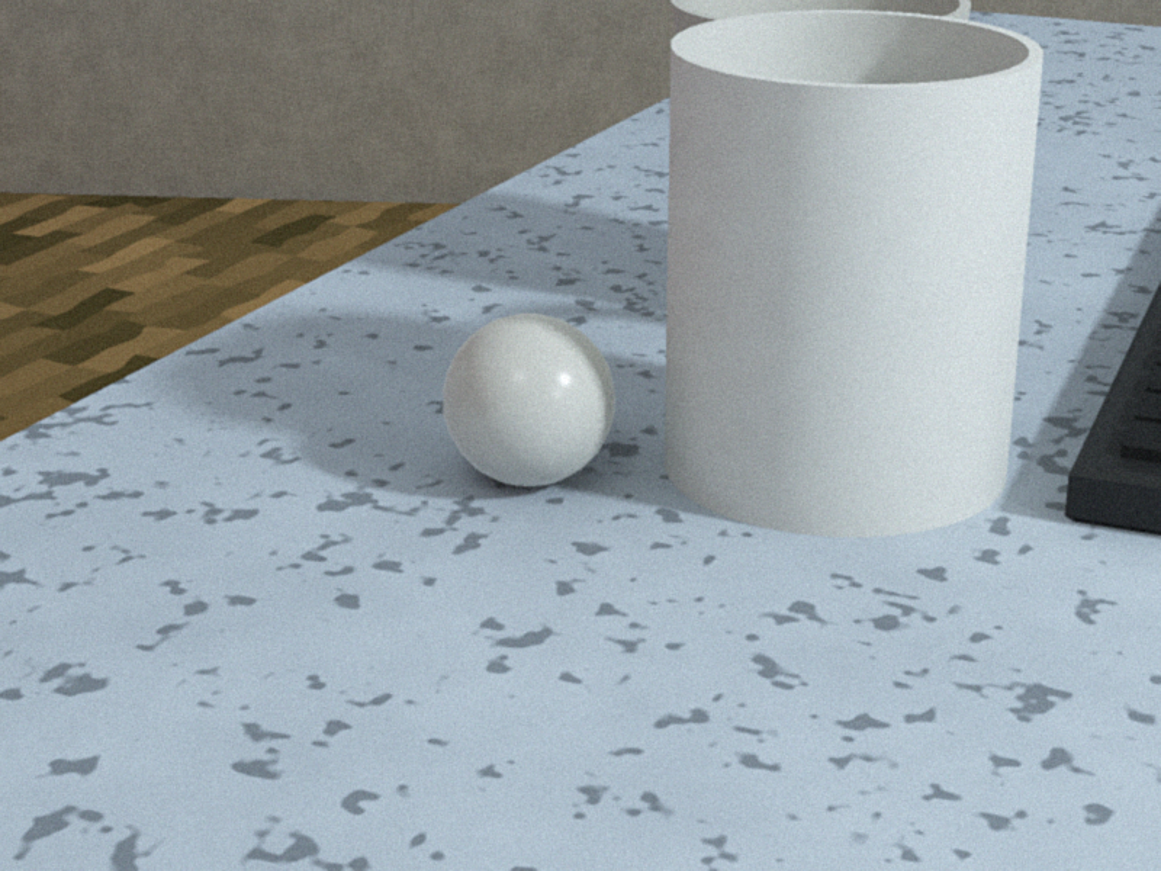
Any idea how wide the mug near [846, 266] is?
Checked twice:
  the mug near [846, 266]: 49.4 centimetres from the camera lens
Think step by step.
Distance ≈ 49.4 cm (as stated)
Opposite edges: (668, 270), (1023, 276)
Size in the image = √((1023 - 668)² + (276 - 270)²) = 355 px
Focal length ≈ 2040 px
Physical size = distance · size in the image / focal length = 49.4 · 355 / 2040 = 8.6 cm
